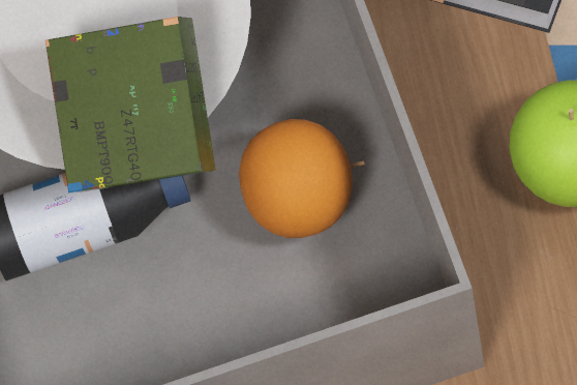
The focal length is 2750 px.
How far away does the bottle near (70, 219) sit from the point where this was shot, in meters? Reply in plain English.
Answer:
I'd estimate 1.57 meters.
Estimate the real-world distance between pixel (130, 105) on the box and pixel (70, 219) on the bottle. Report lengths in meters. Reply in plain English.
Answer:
The distance is about 0.1 meters.
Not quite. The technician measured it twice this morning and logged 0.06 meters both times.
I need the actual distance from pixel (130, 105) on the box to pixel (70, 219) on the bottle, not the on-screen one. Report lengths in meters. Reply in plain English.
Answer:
It comes to 0.06 meters.
